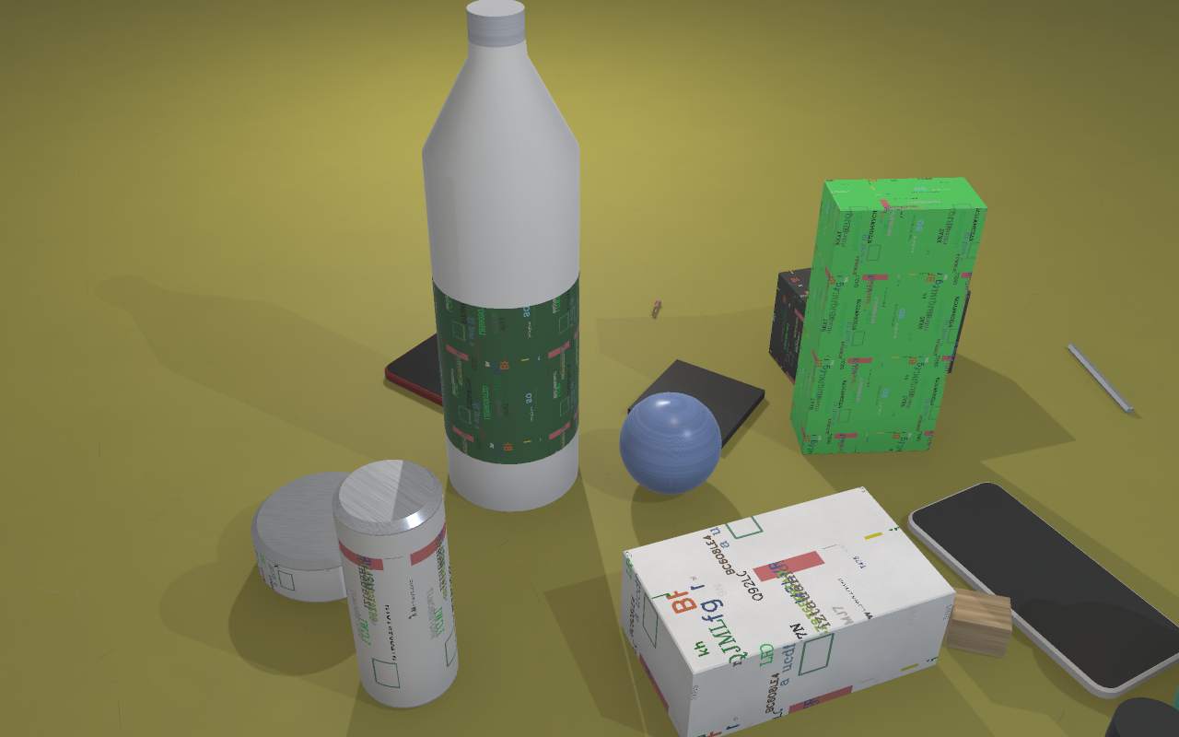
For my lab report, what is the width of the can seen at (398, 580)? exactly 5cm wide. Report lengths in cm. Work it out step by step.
Physical size = 5.0 cm (from the question)
There's nothing to calculate: the width is 5.0 cm.
